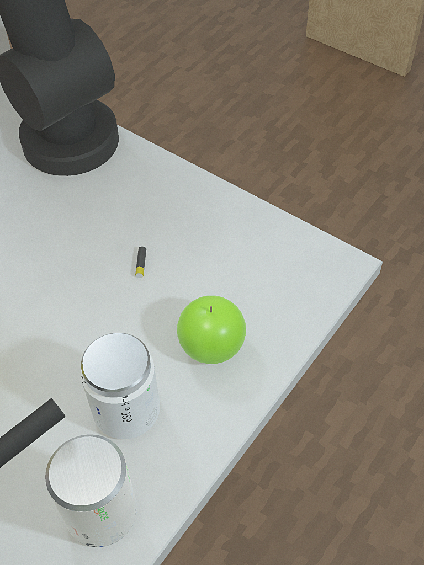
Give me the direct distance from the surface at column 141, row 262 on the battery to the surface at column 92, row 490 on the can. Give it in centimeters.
35 cm.
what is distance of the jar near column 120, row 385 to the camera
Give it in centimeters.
73 cm.
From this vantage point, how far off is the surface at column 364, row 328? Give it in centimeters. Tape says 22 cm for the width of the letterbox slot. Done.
161 cm.
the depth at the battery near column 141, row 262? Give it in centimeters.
95 cm.
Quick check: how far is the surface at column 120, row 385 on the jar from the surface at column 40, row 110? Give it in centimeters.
41 cm.
